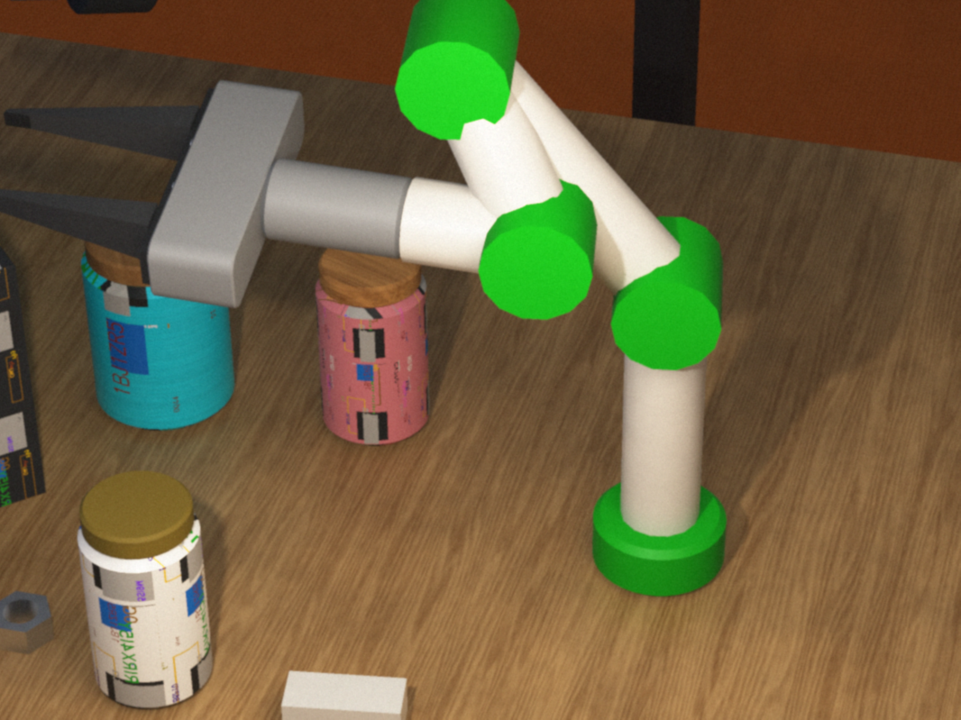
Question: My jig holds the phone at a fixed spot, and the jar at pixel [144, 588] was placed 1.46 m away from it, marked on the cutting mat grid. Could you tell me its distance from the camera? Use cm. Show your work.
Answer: Depth = 146.0 cm (given)
There's nothing to calculate: the depth is 146.0 cm.
